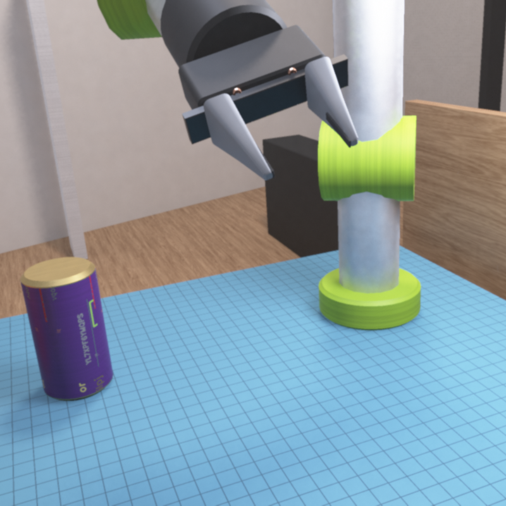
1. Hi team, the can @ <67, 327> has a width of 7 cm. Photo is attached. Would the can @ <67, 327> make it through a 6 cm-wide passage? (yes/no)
No.
